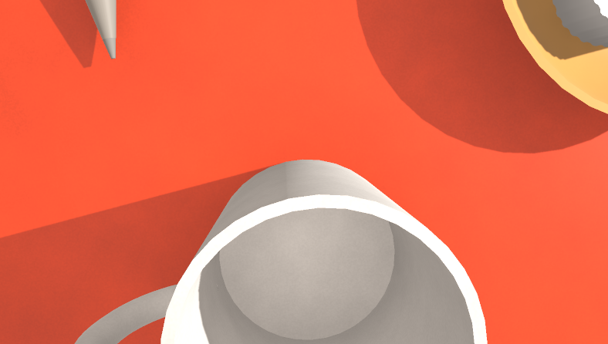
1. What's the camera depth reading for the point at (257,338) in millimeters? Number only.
222
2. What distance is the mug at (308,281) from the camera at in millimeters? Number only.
233
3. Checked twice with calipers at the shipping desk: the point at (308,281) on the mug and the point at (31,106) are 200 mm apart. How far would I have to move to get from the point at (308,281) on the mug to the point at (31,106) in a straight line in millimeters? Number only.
200
